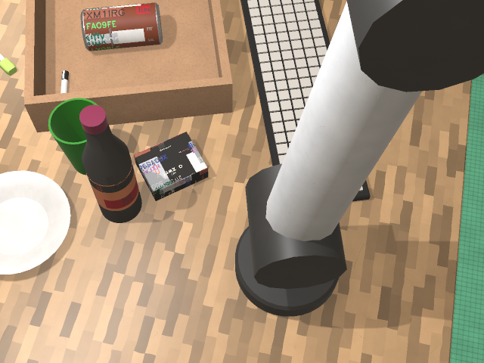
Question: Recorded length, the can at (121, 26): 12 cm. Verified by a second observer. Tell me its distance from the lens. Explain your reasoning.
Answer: Real size = 12.0 cm (given)
Edges: (81, 30), (160, 23)
Size in the image = √((160 - 81)² + (30 - 23)²) = 79 px
Focal length ≈ 690 px
Depth = focal length · real size / size in the image = 690 · 12.0 / 79 = 104.8 cm
